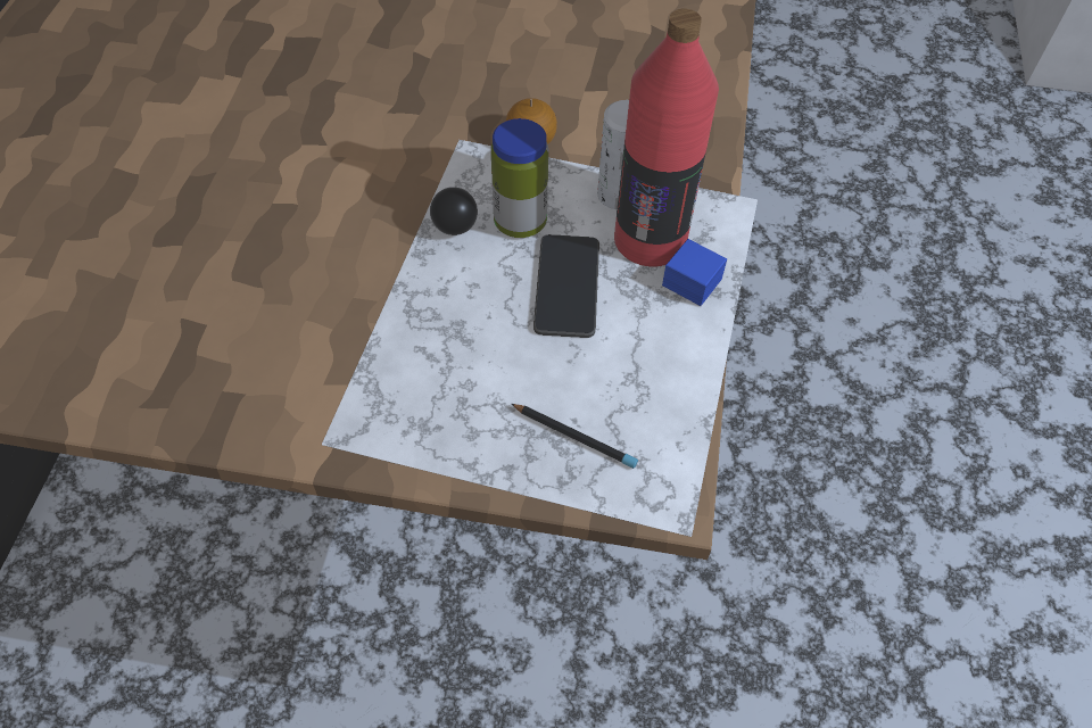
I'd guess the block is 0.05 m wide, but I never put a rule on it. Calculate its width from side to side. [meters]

0.06 m.

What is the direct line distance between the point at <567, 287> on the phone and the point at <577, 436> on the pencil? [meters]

0.2 m.

